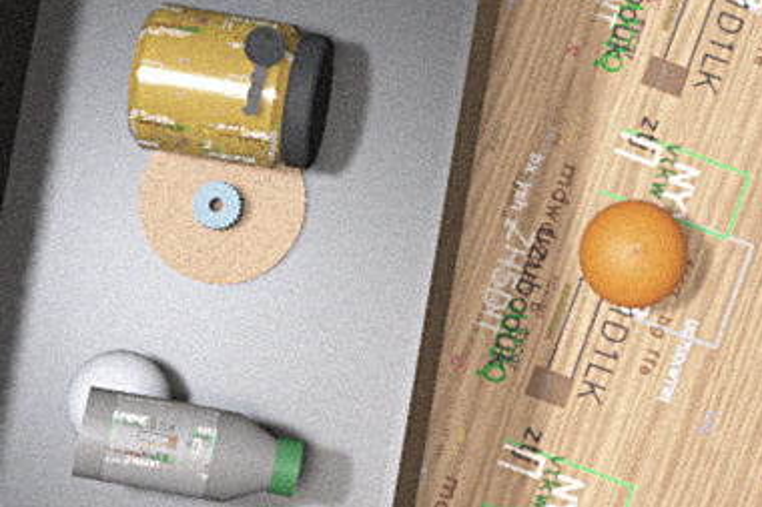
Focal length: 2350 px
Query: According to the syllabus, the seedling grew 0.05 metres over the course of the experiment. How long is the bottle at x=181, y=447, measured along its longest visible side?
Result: That's around 0.11 metres.
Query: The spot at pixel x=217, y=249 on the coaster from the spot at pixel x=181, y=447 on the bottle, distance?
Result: I'd say 0.14 metres.
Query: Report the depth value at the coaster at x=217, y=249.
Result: Estimated at 1.3 metres.
